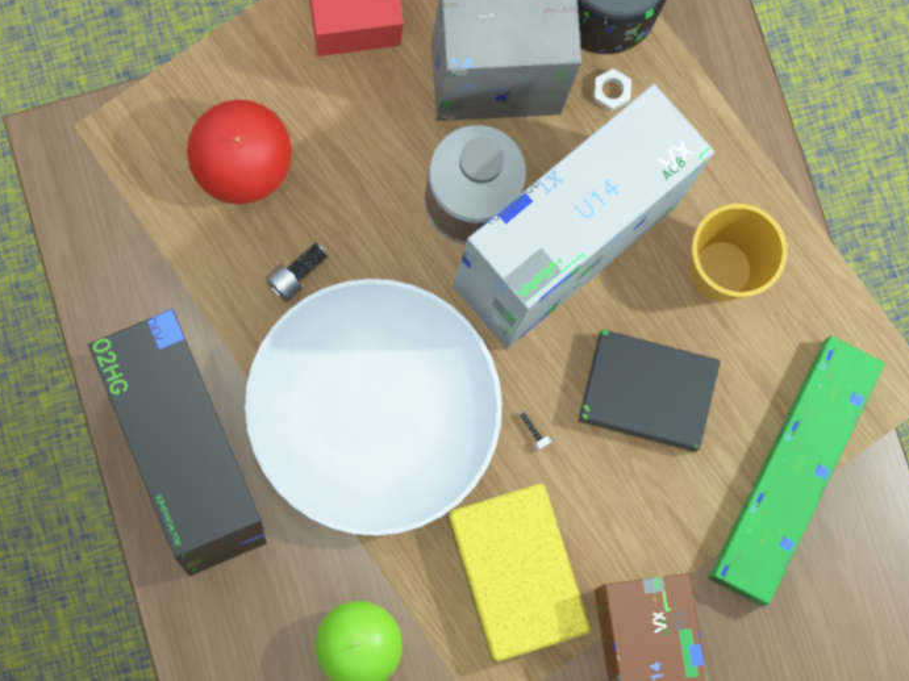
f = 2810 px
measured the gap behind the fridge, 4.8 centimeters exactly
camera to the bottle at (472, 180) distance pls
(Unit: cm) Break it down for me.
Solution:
Real size ~ 6.2 cm
Edges: (438, 145), (498, 212)
Size in pixels = sqrt((498 - 438)**2 + (212 - 145)**2) = 90 px
Distance from the camera = focal length * real size / size in pixels = 2810 * 6.2 / 90 = 193.6 cm
